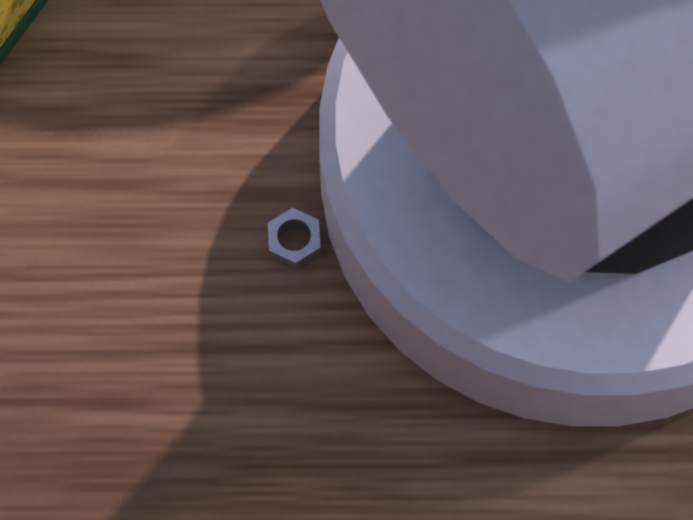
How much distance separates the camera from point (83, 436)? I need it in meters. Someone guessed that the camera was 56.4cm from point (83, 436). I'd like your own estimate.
0.456 meters
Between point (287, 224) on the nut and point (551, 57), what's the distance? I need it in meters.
0.186 meters
